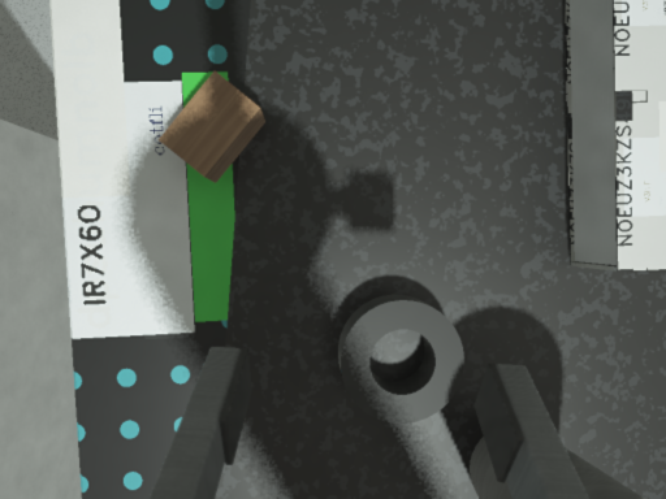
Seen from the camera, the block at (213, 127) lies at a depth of 18.5 cm.
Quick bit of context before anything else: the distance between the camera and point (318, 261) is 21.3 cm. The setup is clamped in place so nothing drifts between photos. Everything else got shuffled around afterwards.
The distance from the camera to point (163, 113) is 20.6 cm.
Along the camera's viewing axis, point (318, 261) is 21.3 cm out.
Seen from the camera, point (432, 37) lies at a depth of 21.2 cm.
